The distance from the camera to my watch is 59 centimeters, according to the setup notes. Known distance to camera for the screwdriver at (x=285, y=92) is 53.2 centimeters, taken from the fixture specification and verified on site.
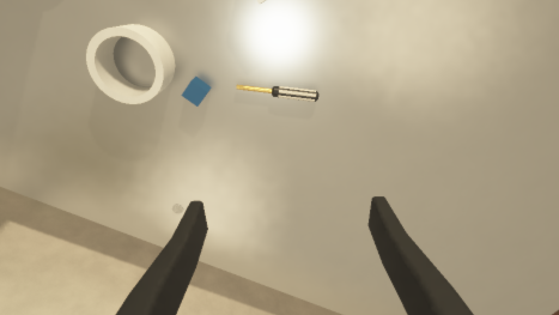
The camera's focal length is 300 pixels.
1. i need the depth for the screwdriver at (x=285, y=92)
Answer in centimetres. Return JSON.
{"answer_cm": 53.2}
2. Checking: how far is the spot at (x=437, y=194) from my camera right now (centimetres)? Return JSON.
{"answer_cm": 66.1}
